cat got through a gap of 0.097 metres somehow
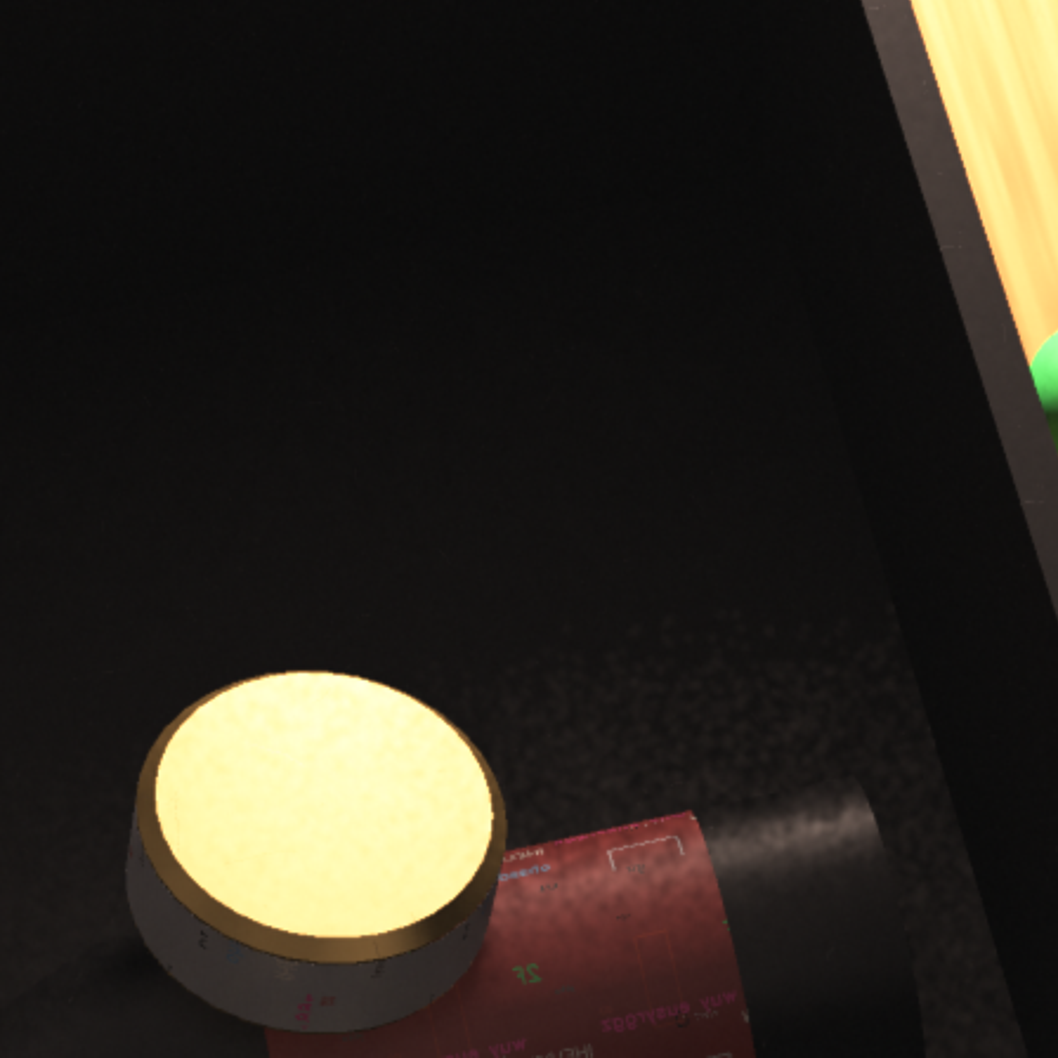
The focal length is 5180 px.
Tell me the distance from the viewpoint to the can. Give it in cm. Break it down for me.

Real span: about 8.3 cm
Opposite edges: (134, 826), (496, 880)
Span in the image = sqrt((496 - 134)^2 + (880 - 826)^2) = 366 px
Distance = focal length * real span / span in the image = 5180 * 8.3 / 366 = 117.5 cm
